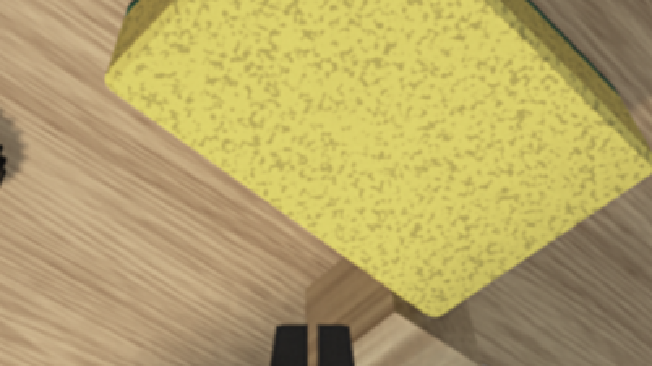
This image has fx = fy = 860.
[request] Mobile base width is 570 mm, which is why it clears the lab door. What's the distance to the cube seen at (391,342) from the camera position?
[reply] 240 mm
